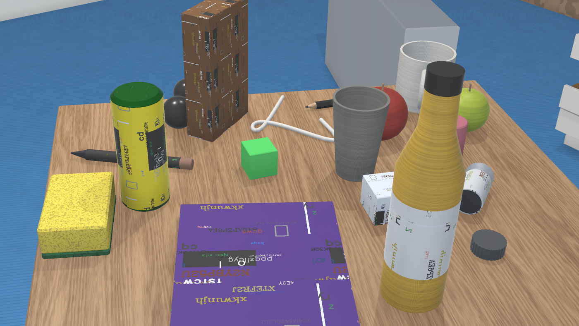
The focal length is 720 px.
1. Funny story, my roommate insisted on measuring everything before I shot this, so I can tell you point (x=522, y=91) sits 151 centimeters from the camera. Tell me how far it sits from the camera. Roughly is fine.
It's 151 centimeters, as stated.
